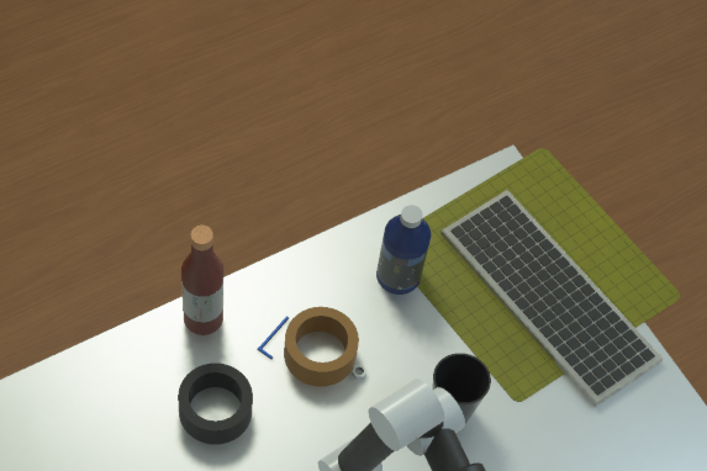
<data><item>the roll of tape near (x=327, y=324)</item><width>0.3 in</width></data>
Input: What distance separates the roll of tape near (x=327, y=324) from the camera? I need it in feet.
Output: I'd estimate 7.1 ft.
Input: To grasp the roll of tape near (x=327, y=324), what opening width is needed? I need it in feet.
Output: That 0.3 in doesn't fit this picture. I'd estimate 0.3 ft.
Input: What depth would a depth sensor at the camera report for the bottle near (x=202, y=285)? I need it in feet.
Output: Somewhere near 6.8 ft.
